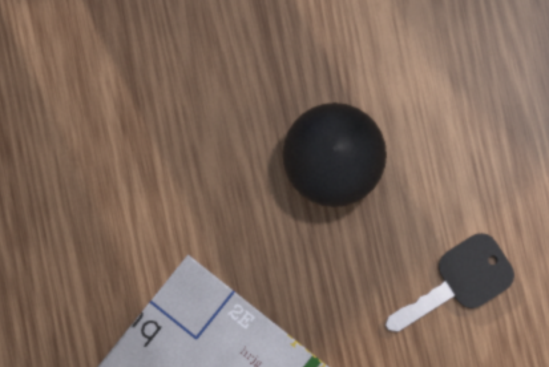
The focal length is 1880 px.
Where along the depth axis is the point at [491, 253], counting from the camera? Around 78.6 centimeters
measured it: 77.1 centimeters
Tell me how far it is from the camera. 77.1 centimeters
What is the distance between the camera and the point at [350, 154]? Around 73.8 centimeters
